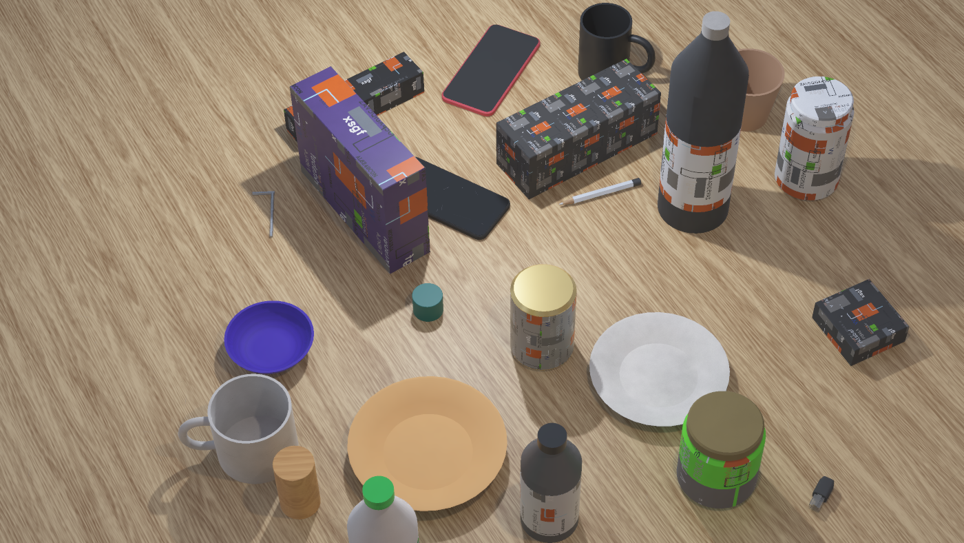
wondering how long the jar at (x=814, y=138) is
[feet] 0.5 feet
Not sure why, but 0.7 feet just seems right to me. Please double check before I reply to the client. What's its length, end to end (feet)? 0.5 feet
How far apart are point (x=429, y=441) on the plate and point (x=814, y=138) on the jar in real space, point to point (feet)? 1.9 feet
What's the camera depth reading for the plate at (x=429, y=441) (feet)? 6.3 feet
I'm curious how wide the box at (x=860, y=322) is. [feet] 0.3 feet
